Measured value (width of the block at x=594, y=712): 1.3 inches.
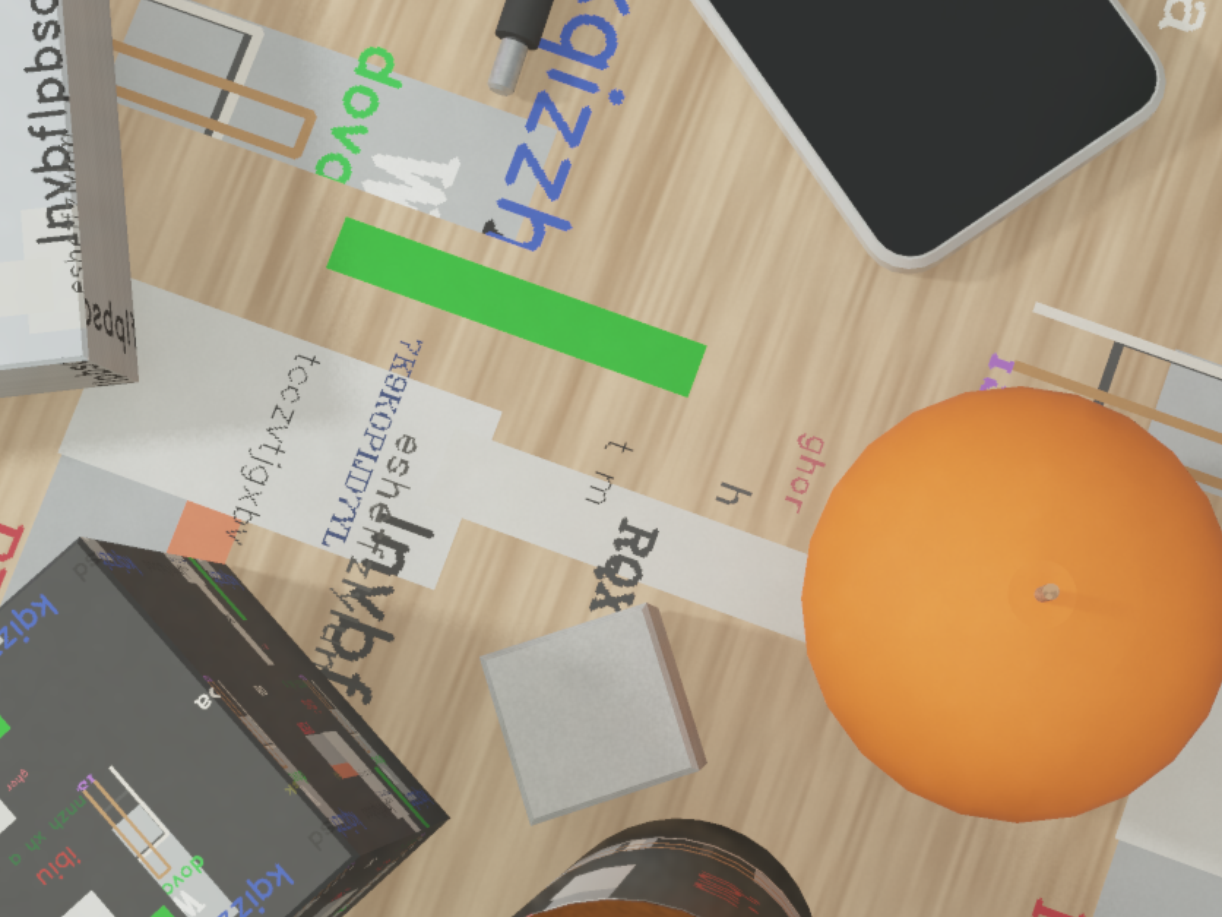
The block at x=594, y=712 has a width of 1.3 inches.
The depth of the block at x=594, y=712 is 13 inches.
